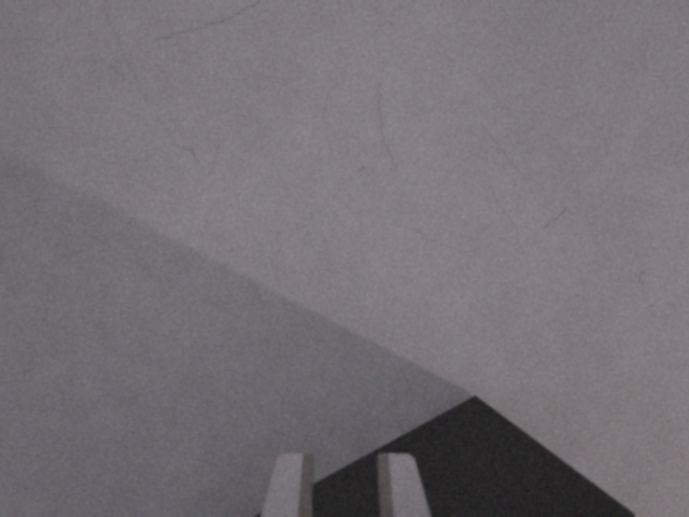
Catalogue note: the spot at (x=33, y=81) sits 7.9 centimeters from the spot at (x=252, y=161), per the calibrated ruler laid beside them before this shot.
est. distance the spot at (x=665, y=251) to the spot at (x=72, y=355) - 23 centimeters
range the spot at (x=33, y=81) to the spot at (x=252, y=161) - 7.9 centimeters
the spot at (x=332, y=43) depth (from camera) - 23.6 centimeters
